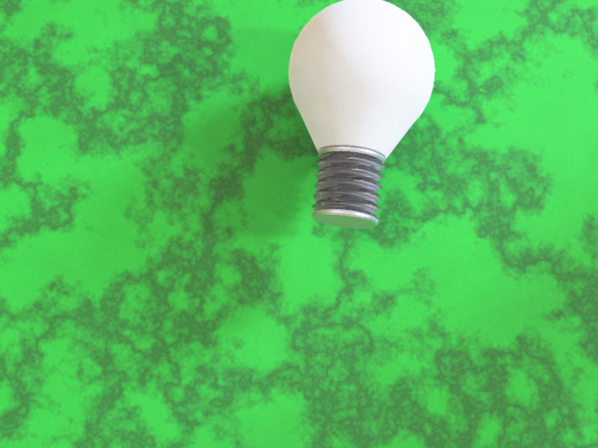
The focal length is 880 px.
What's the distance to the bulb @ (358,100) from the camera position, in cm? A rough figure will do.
Approximately 31 centimetres
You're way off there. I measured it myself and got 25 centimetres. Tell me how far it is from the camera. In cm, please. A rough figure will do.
25 centimetres
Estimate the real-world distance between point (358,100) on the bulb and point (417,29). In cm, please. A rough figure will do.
Approximately 3 centimetres
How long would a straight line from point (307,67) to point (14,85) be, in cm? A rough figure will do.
Approximately 10 centimetres
